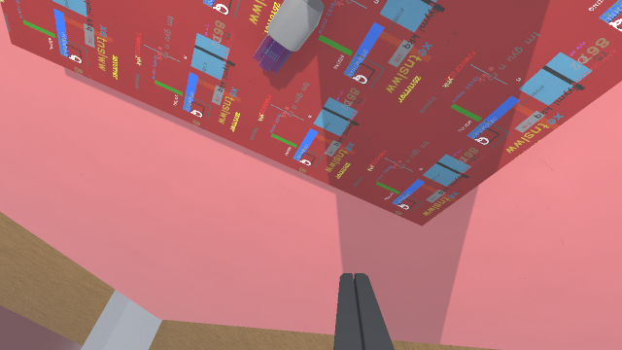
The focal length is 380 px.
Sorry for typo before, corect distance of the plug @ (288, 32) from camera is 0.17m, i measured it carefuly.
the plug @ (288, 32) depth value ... 0.17m.
